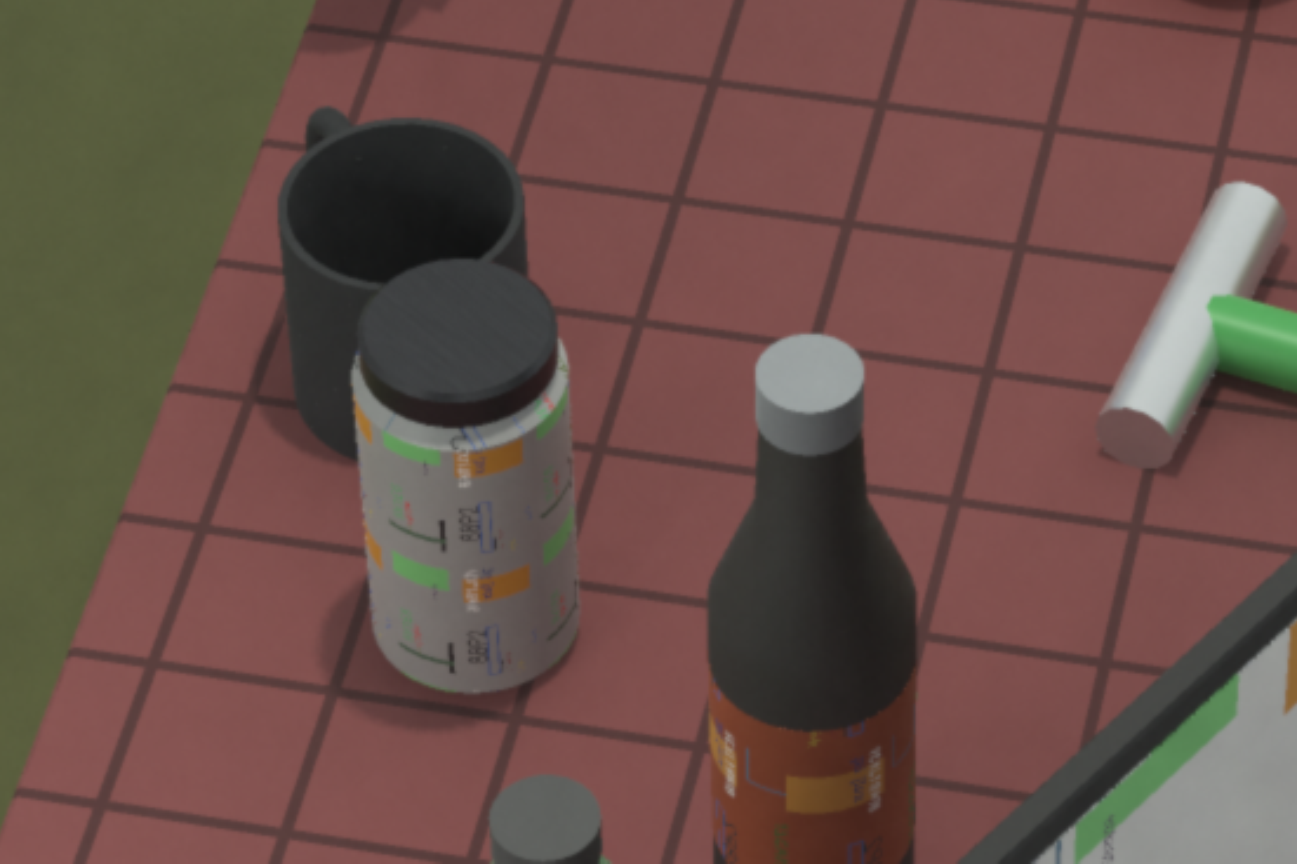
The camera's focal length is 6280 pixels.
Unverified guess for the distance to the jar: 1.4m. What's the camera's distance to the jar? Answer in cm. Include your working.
True span ≈ 6.4 cm
Edges: (361, 480), (573, 470)
Span in pixels = √((573 - 361)² + (480 - 470)²) = 212 px
Distance = focal length × true span / span in pixels = 6280 × 6.4 / 212 = 189.6 cm
